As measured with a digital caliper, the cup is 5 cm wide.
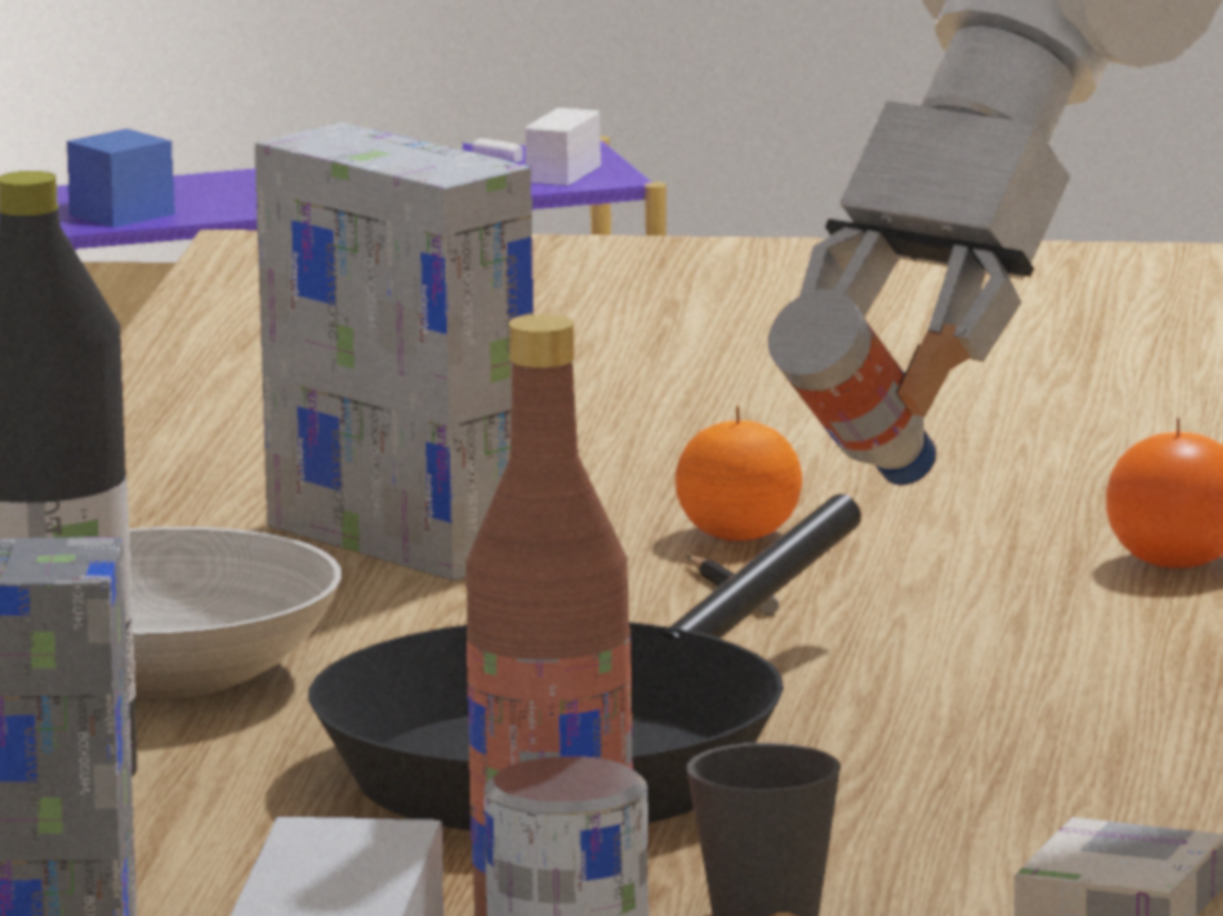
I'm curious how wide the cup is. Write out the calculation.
Physical size ≈ 5.0 cm (as stated)
No estimate is needed, so the answer is 5.0 cm.
